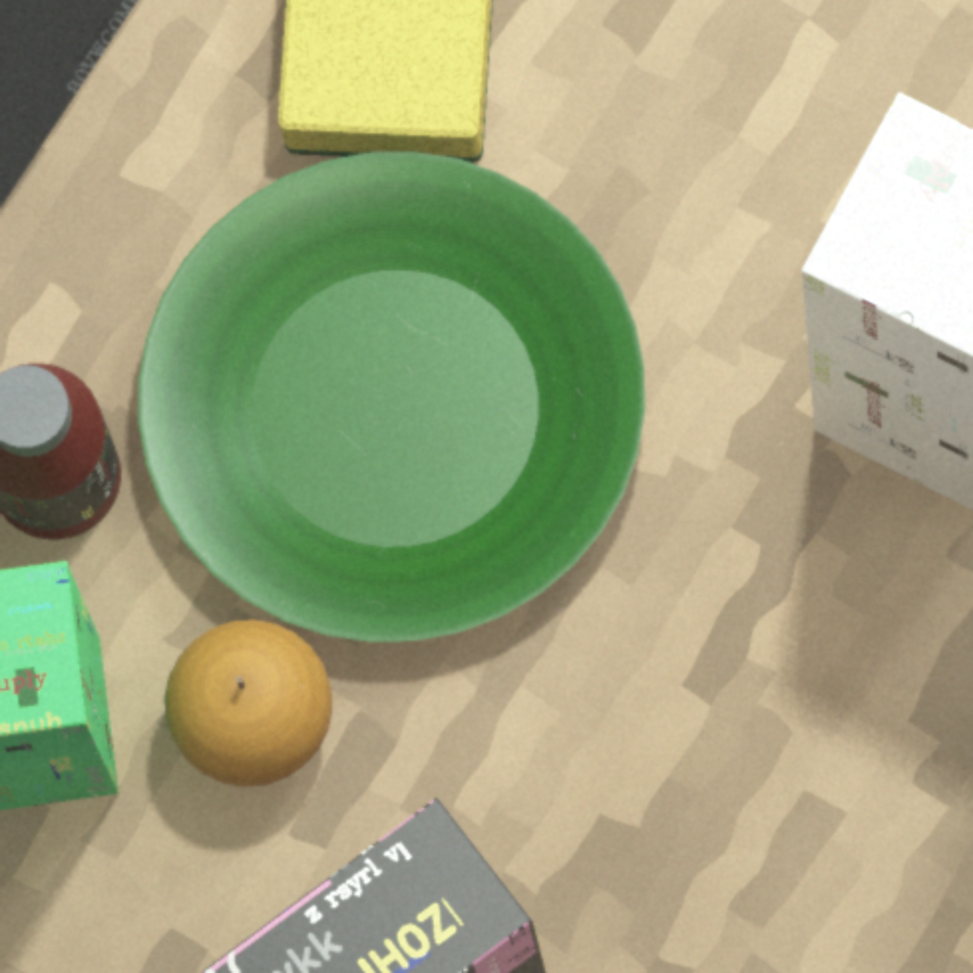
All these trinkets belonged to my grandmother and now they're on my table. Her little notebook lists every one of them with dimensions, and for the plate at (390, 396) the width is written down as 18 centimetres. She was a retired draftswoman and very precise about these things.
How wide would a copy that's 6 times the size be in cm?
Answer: 108 centimetres
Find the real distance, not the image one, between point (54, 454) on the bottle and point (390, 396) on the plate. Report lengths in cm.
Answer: 14 centimetres
